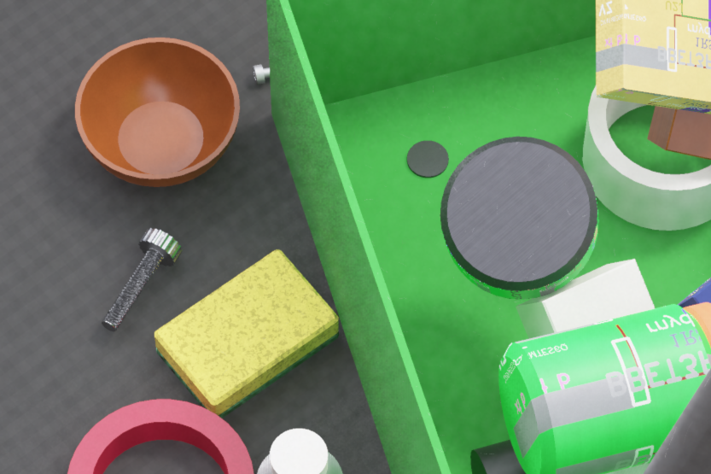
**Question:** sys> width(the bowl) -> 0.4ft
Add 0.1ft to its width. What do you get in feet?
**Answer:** 0.5ft

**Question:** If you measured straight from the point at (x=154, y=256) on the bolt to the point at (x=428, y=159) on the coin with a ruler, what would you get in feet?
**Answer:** about 0.7ft

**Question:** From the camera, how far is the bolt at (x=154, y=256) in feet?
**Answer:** about 7.3ft

